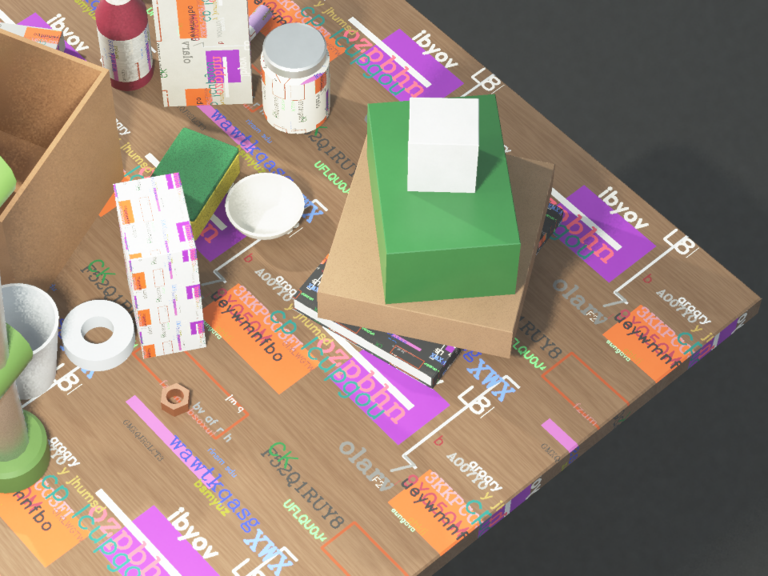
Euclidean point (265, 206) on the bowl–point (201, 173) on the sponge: 0.07 m.
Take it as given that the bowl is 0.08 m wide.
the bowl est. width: 0.08 m.
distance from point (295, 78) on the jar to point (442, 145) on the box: 0.28 m.
